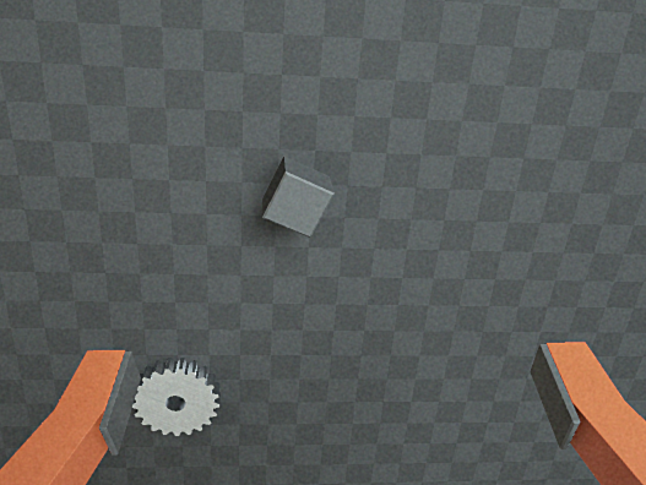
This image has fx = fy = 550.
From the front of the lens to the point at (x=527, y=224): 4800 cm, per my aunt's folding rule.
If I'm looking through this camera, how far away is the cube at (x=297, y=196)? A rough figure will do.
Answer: 19 cm
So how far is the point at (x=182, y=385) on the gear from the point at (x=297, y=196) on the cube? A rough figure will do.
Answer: 10 cm
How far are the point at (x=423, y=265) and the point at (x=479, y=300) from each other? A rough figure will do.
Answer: 3 cm
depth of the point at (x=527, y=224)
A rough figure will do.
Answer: It looks closer to 23 cm, so I'd double-check that 4800 cm.
